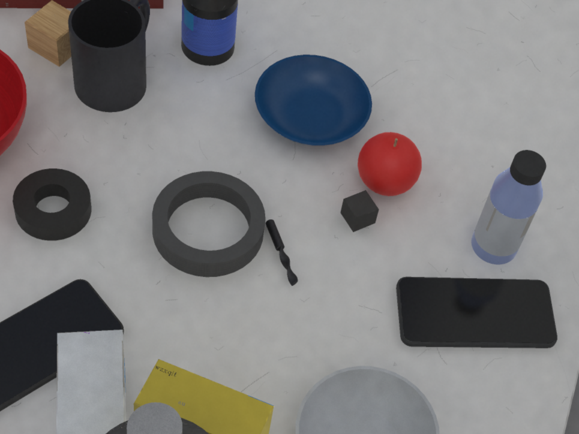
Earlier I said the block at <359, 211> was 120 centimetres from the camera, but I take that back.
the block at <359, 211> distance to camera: 108.5 centimetres.
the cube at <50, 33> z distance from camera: 112 centimetres.
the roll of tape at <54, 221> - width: 6.8 centimetres.
